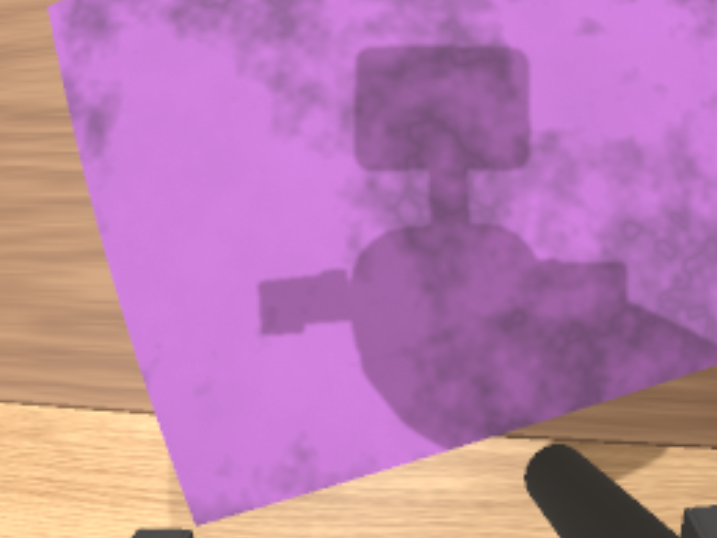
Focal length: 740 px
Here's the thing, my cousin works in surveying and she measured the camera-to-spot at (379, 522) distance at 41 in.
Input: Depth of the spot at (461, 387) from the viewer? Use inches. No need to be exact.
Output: around 13 in
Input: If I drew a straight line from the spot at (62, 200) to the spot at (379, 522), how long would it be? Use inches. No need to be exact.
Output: around 33 in
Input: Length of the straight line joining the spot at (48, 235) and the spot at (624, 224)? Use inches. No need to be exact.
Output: around 11 in
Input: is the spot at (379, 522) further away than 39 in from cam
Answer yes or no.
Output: yes
